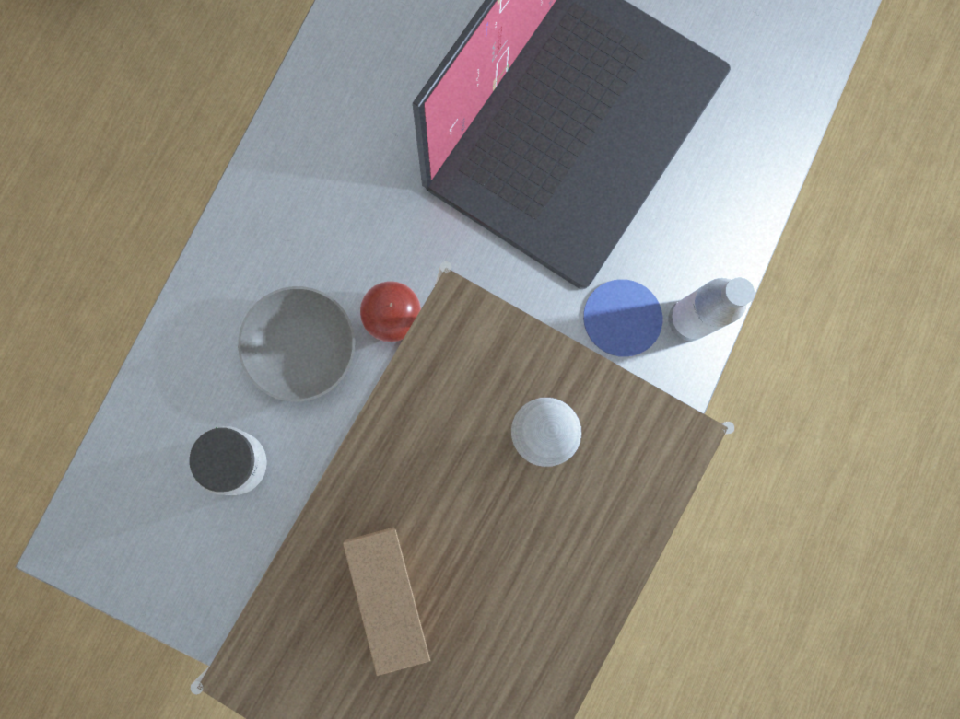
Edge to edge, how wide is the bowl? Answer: Roughly 13.5 cm.
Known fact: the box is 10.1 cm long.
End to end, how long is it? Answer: 10.1 cm.
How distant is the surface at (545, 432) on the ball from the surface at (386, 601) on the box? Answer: Roughly 17.7 cm.
